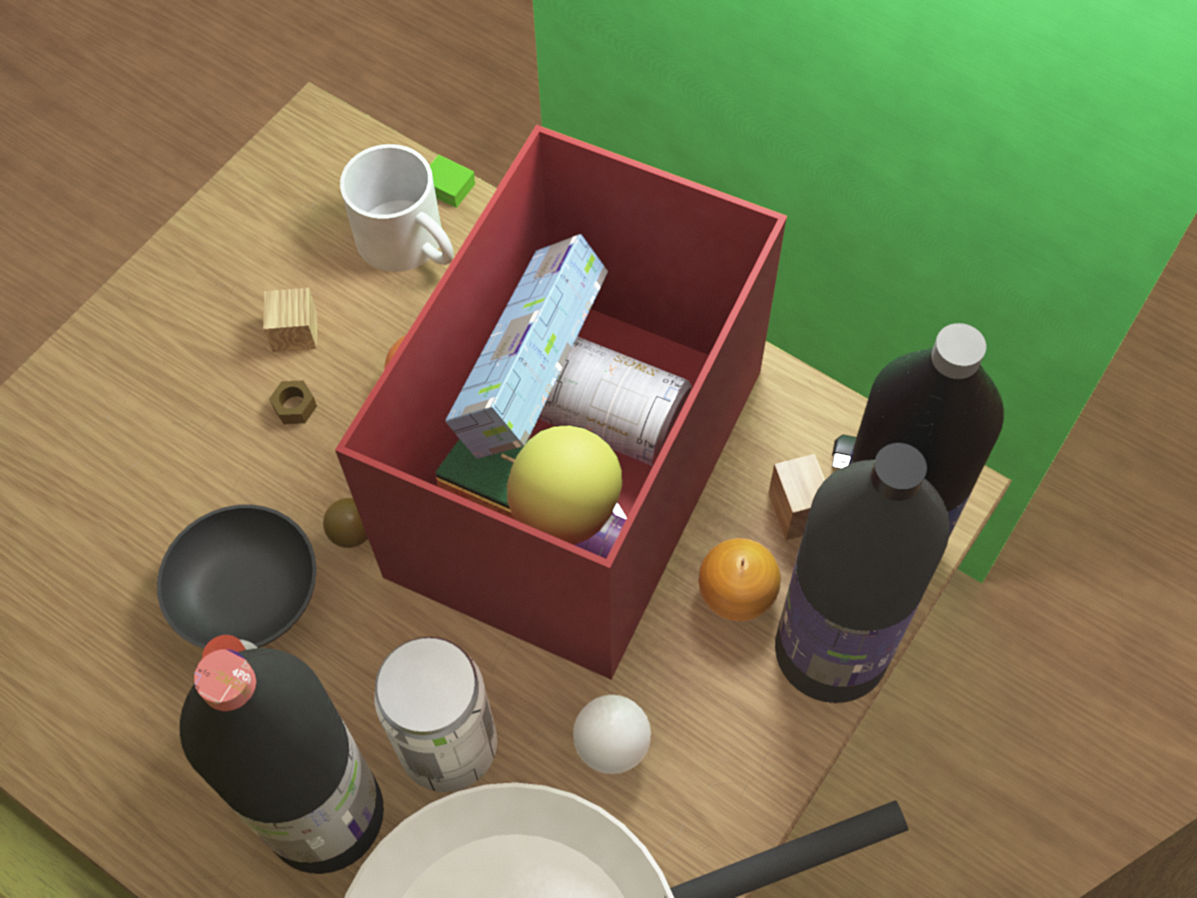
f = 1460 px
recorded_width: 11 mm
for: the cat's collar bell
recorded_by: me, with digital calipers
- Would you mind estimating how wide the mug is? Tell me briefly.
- The width across the mug works out to 74 mm.
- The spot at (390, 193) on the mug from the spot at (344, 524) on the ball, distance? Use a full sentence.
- Measured point to point, the spot at (390, 193) on the mug and the spot at (344, 524) on the ball are 337 mm apart.
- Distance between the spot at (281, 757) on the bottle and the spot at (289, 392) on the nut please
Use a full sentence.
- Going straight from the spot at (281, 757) on the bottle to the spot at (289, 392) on the nut covers 455 mm.
